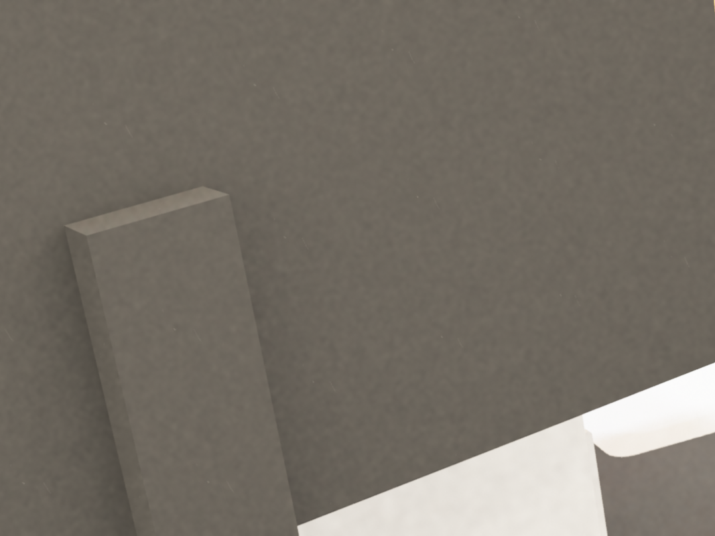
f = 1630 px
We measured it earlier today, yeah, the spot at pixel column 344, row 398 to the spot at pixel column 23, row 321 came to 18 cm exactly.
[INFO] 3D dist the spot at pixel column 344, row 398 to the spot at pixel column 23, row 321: 18 cm
